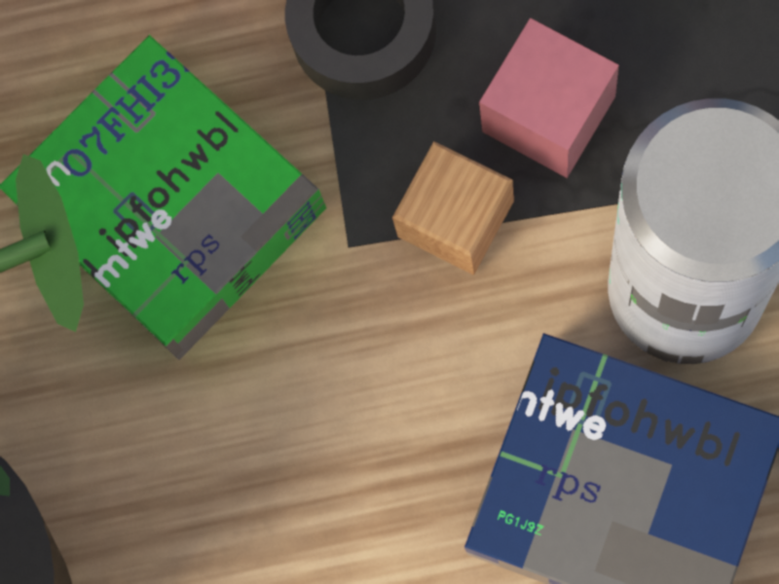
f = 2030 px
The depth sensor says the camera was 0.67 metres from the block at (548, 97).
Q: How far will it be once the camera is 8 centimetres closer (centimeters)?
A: 59
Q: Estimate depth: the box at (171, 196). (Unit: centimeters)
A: 68.1
